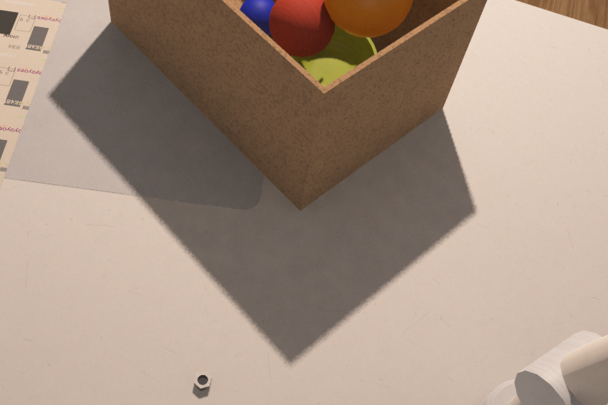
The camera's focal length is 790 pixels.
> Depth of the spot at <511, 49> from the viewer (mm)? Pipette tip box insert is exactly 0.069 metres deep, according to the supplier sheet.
880 mm
